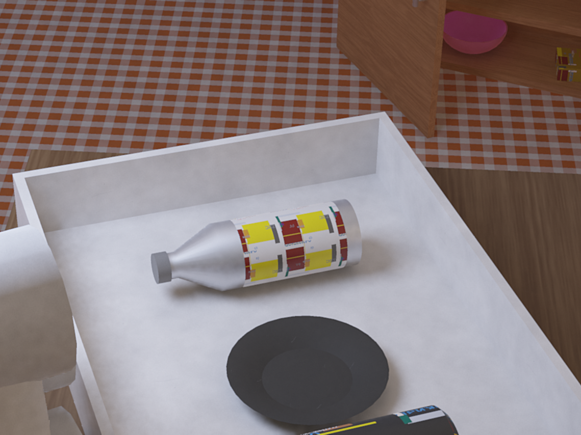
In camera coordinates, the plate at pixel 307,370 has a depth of 142cm.
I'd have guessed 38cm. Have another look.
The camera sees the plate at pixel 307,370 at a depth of 142cm.
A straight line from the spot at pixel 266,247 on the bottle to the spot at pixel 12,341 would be 50cm long.
